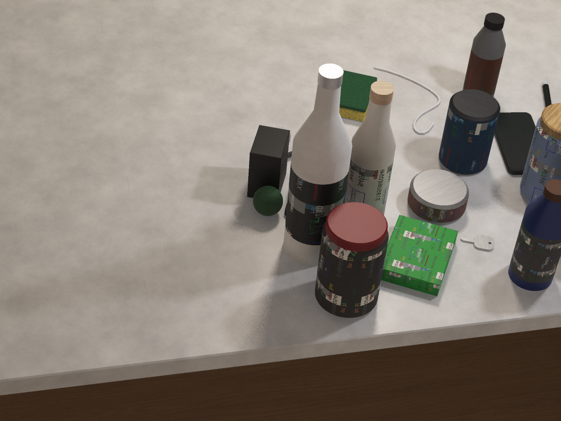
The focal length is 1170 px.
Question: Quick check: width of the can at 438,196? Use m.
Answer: 0.08 m

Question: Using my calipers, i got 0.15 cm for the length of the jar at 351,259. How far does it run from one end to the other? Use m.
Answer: That 0.15 cm doesn't fit this picture. I'd estimate 0.15 m.

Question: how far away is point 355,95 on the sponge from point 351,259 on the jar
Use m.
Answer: 0.46 m

